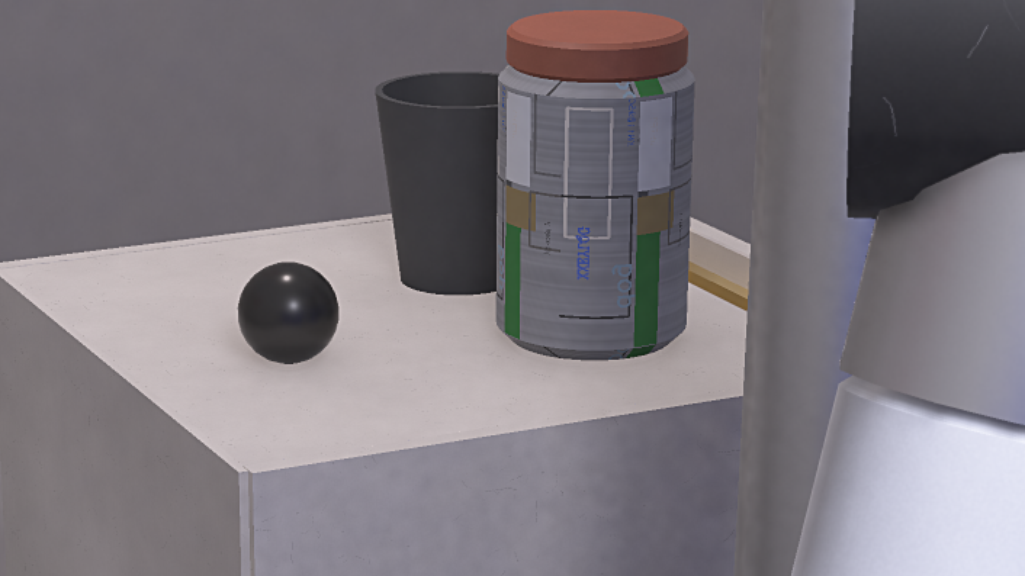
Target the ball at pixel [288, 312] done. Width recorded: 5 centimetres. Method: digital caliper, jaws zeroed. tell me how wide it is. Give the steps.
True size = 5.0 cm (from the question)
No estimate is needed, so the answer is 5.0 cm.
